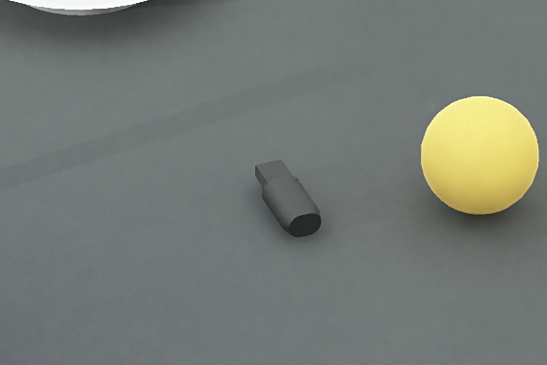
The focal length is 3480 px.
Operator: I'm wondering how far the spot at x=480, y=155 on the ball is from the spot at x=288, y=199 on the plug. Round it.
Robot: approx. 0.1 m
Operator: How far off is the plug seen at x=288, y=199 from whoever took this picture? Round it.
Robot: approx. 1.6 m
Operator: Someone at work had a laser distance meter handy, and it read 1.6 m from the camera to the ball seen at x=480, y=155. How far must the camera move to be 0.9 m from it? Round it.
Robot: 0.7 m
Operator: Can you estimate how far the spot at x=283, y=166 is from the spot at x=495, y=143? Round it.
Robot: approx. 0.1 m
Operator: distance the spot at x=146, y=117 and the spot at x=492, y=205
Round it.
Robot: approx. 0.2 m
